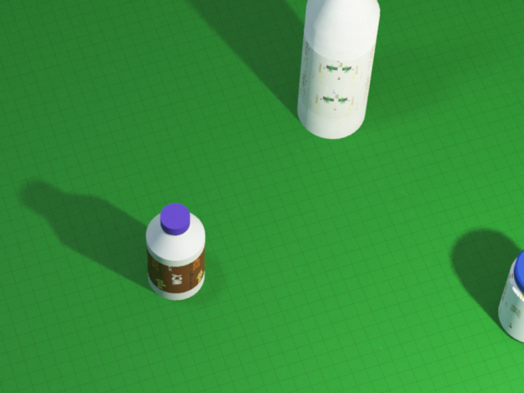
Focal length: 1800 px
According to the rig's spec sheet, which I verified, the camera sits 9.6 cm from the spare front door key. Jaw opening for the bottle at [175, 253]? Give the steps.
Distance from the camera ≈ 182.8 cm
Opposite edges: (147, 251), (204, 251)
Size in the image = 204 − 147 = 57 px
Real size = distance from the camera × size in the image ÷ focal length = 182.8 × 57 ÷ 1800 = 5.8 cm
